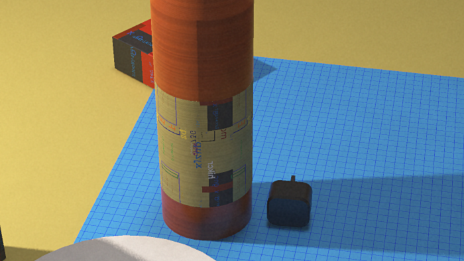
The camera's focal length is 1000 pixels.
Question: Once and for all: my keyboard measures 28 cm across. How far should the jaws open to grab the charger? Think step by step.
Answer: Depth ~ 94.1 cm
Edge pixels: (268, 198), (311, 202)
Span in pixels = sqrt((311 - 268)**2 + (202 - 198)**2) = 43 px
Physical span = depth * span in pixels / focal length = 94.1 * 43 / 1000 = 4.0 cm
